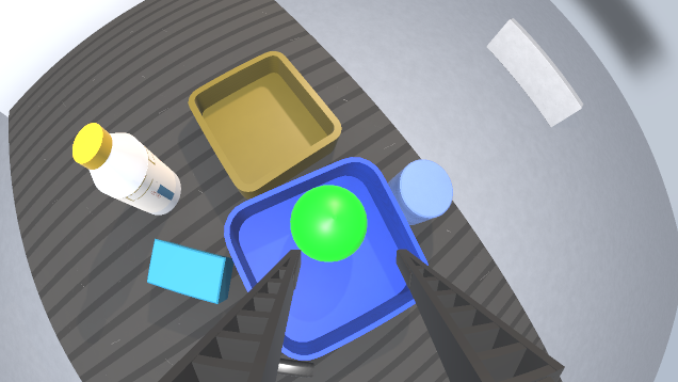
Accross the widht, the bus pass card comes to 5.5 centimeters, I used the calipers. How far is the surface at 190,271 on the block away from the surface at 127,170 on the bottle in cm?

~9.8 centimeters

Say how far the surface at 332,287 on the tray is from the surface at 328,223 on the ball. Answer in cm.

~8.6 centimeters

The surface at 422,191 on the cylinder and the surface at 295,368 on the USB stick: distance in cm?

~20.6 centimeters

